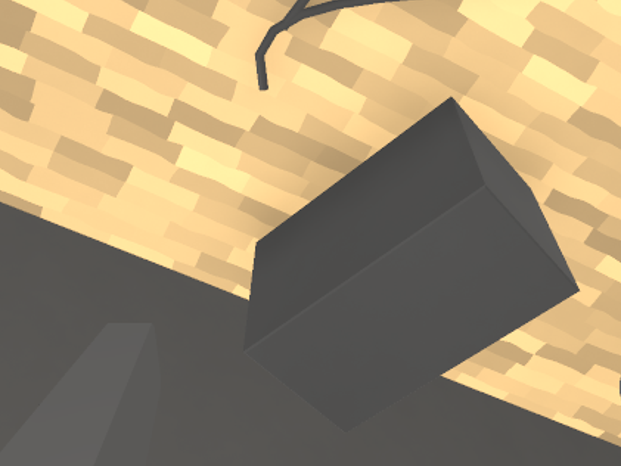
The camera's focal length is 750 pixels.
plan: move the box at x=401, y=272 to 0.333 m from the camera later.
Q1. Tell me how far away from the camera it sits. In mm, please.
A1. around 299 mm

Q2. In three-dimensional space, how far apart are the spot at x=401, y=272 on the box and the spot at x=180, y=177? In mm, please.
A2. around 129 mm

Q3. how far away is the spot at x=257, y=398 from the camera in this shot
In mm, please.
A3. around 756 mm

